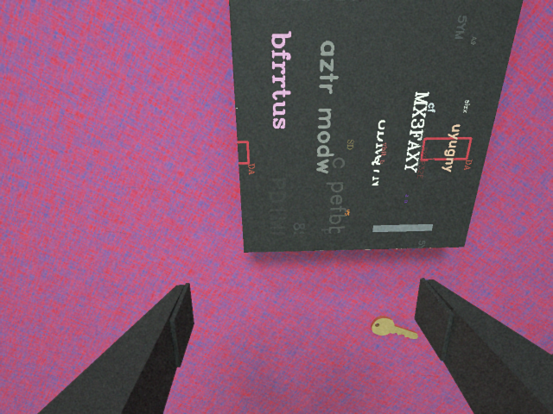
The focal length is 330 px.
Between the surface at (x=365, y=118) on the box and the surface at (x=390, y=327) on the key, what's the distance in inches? ~7.5 in
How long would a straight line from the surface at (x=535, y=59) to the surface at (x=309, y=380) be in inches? ~12.3 in
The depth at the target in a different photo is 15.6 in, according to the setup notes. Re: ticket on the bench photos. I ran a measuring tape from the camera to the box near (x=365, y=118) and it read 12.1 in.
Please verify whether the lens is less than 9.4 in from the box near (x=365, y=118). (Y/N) N
